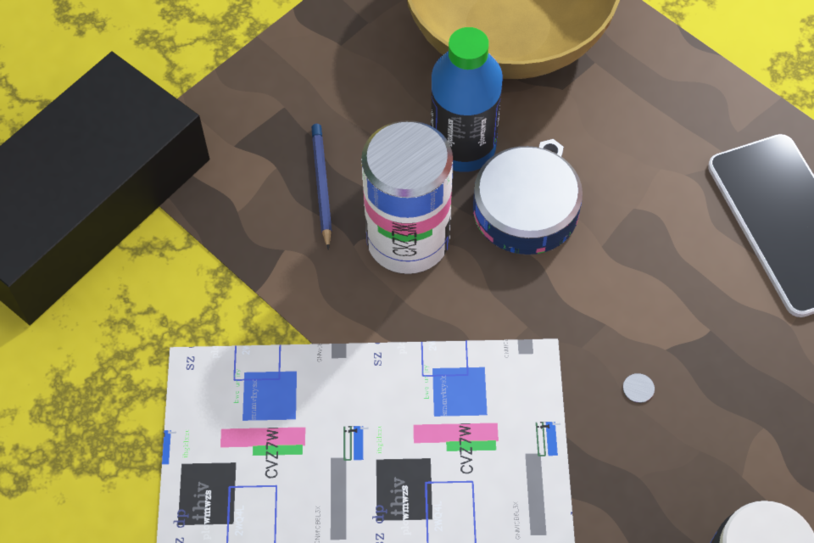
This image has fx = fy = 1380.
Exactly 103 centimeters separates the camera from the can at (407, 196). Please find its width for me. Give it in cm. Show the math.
Distance from the camera ~ 103.0 cm (given)
Opposite edges: (364, 197), (450, 197)
Size in pixels = 450 - 364 = 86 px
Physical size = distance from the camera * size in pixels / focal length = 103.0 * 86 / 1380 = 6.4 cm
